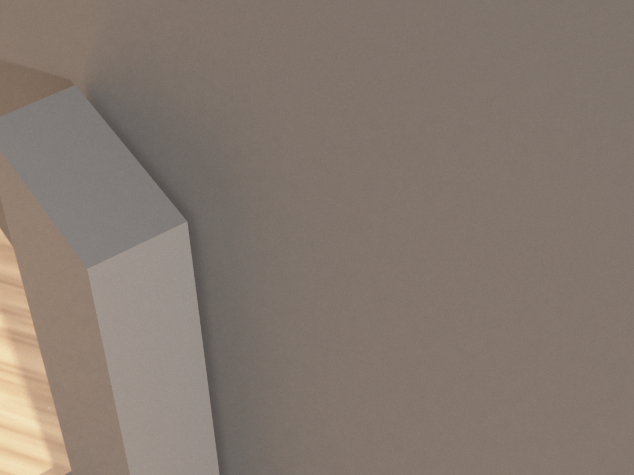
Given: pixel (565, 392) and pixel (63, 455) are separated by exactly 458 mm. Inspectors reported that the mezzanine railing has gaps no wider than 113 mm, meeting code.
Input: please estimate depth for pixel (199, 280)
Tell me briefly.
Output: 359 mm.
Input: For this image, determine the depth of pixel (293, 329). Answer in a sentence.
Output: The camera is 314 mm from pixel (293, 329).
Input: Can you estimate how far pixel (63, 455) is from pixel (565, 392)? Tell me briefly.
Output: Straight line: 458 mm.
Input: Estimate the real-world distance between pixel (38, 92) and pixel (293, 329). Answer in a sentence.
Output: I get 141 mm.
